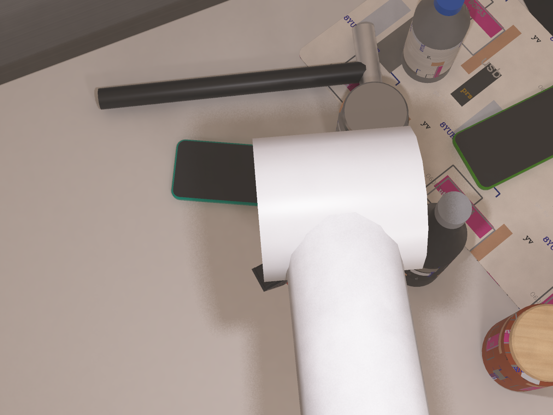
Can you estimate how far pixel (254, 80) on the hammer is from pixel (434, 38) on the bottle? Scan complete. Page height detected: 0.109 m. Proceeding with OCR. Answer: 0.213 m
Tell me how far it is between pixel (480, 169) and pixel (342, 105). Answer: 0.198 m
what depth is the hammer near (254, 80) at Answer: 1.022 m
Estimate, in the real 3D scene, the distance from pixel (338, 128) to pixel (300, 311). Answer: 0.427 m
